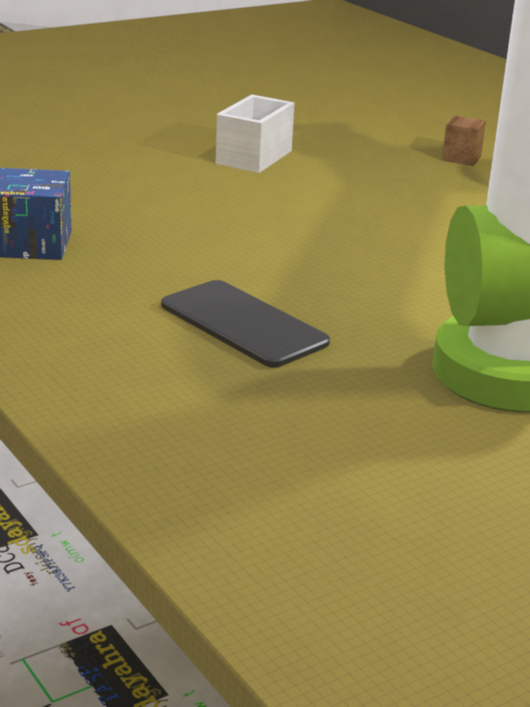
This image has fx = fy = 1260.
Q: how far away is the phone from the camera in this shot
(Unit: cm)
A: 110.9 centimetres
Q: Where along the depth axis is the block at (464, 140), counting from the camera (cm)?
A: 151.5 centimetres
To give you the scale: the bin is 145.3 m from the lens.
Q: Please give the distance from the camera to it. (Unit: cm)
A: It looks closer to 145.3 centimetres, so I'd double-check that 145.3 m.
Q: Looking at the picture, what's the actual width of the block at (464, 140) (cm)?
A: 4.7 centimetres
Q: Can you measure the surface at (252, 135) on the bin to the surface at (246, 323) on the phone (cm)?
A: 41 centimetres
